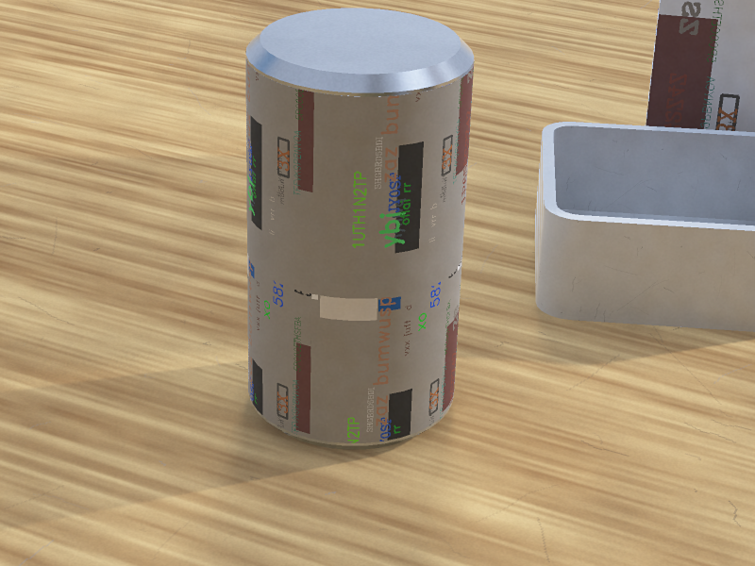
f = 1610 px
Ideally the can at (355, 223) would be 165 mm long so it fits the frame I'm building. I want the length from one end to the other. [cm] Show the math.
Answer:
Distance from the camera: about 48.9 cm
Opposite edges: (359, 8), (359, 449)
Span in the image = 449 - 8 = 441 px
True span = distance from the camera * span in the image / focal length = 48.9 * 441 / 1610 = 13.4 cm
